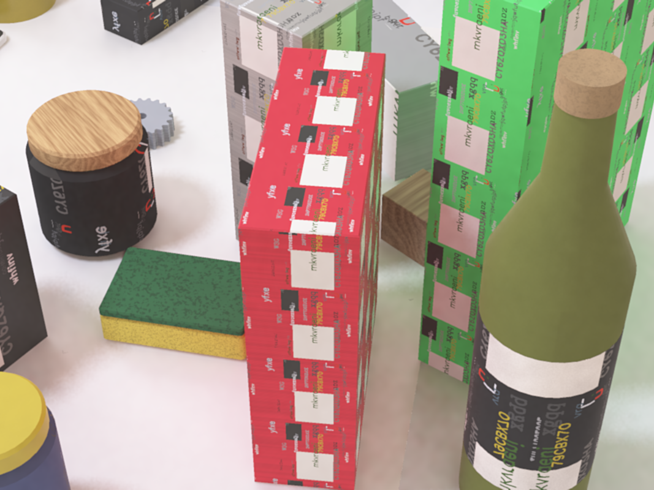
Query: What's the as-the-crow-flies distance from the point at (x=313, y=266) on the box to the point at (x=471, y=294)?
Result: 164 mm
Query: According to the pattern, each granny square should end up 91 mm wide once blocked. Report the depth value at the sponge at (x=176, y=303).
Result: 824 mm
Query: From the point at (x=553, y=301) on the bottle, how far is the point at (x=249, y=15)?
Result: 287 mm
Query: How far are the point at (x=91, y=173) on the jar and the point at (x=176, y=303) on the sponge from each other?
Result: 109 mm
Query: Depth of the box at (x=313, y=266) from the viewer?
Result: 626 mm
